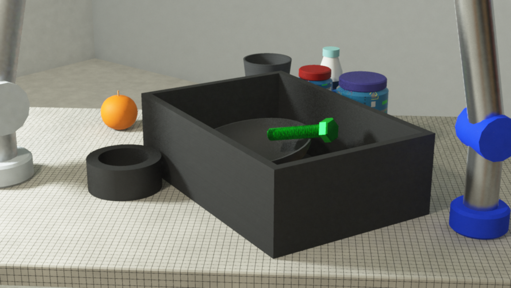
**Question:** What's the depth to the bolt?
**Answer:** 1.31 m

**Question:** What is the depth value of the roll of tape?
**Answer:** 1.26 m

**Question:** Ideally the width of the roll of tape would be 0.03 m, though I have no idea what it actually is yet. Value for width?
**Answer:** 0.11 m

